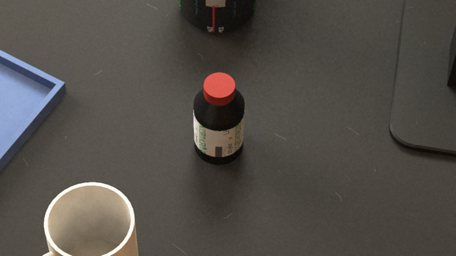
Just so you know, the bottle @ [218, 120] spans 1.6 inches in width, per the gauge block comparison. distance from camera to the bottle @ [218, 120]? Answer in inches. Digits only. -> 35.4
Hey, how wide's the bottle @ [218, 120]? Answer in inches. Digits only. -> 1.6
